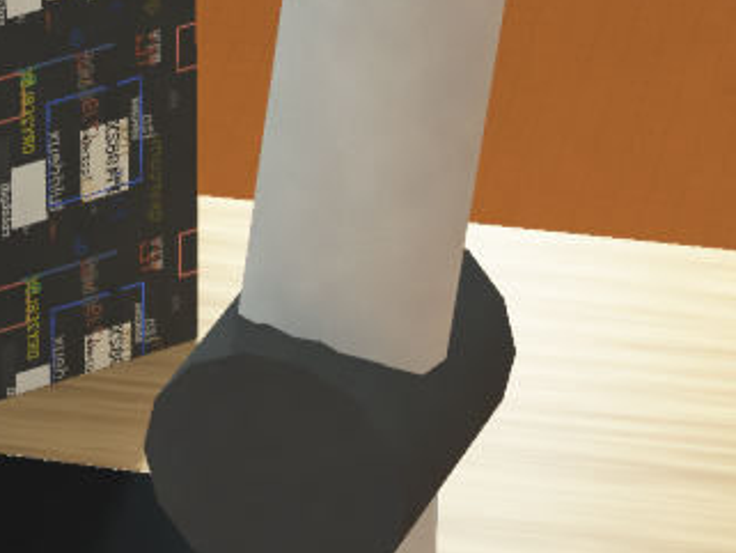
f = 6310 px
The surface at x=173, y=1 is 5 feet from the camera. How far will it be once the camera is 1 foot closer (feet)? 4 feet
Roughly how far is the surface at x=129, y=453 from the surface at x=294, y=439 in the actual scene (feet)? 1 foot
